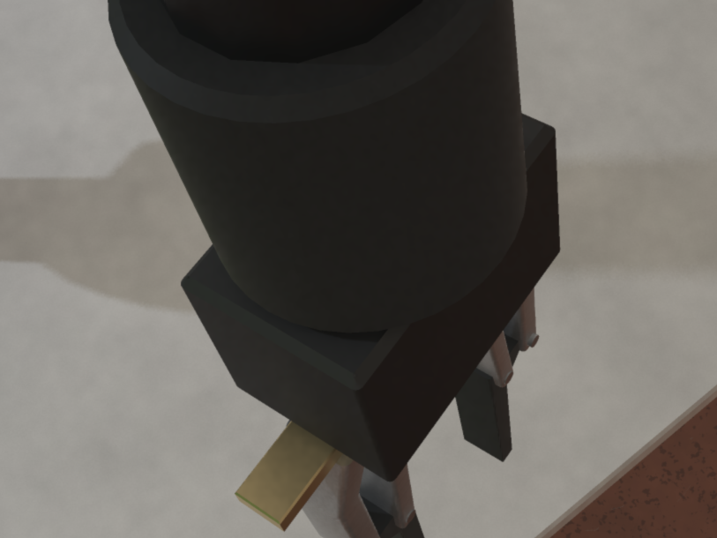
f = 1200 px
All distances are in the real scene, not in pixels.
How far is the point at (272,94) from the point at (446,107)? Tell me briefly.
Close to 30 mm.
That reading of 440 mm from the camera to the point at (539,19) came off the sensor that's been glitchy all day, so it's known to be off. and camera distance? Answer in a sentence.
It's about 754 mm away.
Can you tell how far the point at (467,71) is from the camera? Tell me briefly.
Close to 196 mm.
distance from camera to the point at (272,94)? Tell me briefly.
Roughly 187 mm from the viewpoint.
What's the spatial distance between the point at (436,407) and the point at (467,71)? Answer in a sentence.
I get 112 mm.
